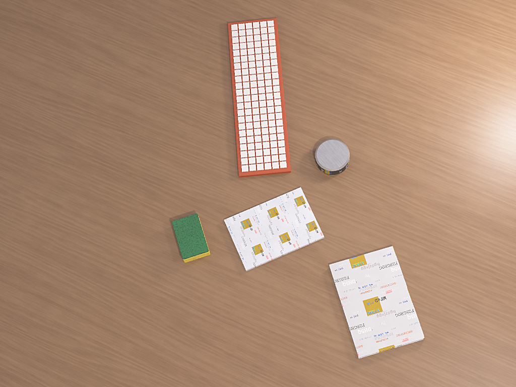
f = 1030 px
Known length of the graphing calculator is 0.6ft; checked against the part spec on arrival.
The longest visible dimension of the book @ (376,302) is 0.8ft.
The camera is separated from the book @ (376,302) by 7.9ft.
